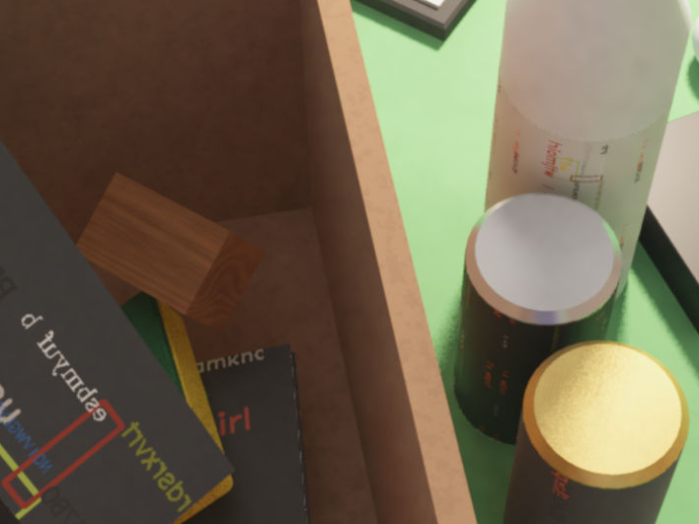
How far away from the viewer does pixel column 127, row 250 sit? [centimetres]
Roughly 72.2 cm.
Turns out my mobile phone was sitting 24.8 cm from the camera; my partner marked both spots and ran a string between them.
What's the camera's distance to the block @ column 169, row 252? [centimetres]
Roughly 71.1 cm.
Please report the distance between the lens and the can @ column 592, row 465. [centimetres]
Roughly 62.9 cm.
